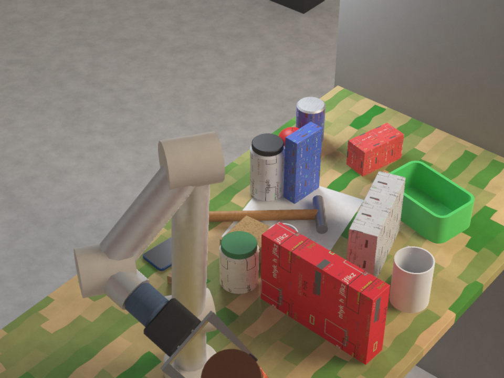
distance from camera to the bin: 2.55m
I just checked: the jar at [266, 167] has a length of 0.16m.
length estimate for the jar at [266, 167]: 0.16m
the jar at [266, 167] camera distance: 2.4m
